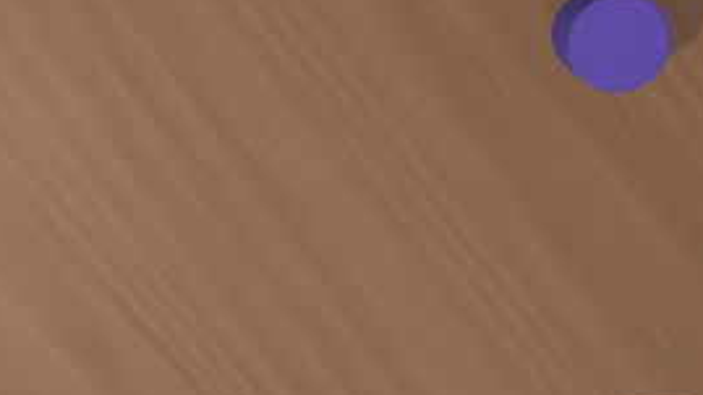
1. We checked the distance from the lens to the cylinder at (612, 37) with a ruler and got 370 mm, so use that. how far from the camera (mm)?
370
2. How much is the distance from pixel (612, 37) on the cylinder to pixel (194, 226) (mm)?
199
